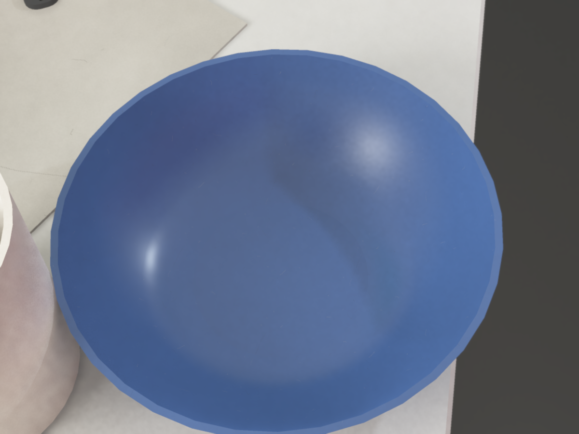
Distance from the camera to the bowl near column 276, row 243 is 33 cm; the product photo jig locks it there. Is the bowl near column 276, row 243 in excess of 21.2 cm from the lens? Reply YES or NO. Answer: YES
